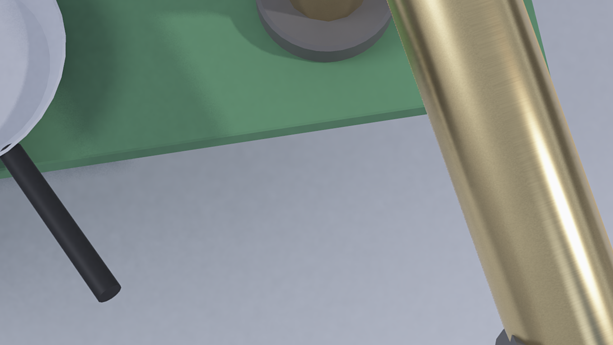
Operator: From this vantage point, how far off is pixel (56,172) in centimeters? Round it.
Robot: Approximately 157 centimetres
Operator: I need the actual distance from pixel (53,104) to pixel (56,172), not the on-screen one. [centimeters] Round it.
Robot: Approximately 82 centimetres
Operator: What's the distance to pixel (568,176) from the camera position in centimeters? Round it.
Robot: Approximately 49 centimetres
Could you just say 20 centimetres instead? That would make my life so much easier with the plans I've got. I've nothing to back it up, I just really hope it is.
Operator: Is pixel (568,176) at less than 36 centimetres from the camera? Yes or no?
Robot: No
